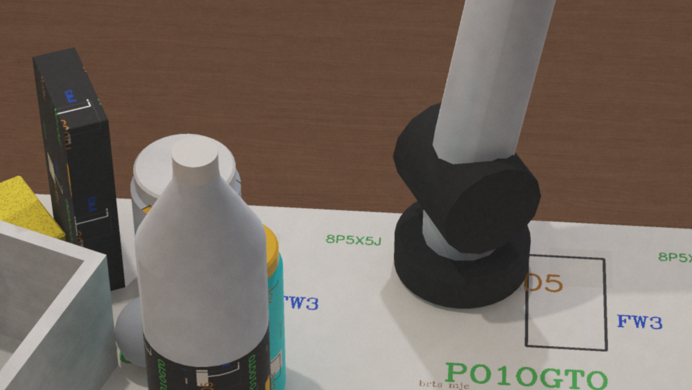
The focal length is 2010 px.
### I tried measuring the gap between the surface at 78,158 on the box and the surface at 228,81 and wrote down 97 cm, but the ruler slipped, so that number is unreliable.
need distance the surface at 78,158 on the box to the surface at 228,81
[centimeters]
127 cm.

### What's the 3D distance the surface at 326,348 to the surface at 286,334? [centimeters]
3 cm.

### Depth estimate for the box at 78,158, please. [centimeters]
153 cm.

